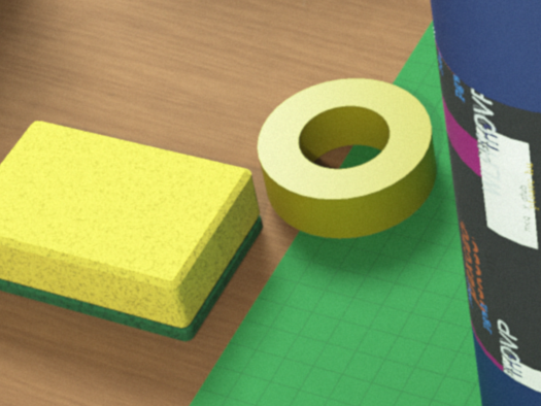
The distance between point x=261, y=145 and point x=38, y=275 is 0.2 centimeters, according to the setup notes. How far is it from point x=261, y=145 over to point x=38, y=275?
About 8.9 centimeters, going by the photo. Is 0.2 centimeters a typo?

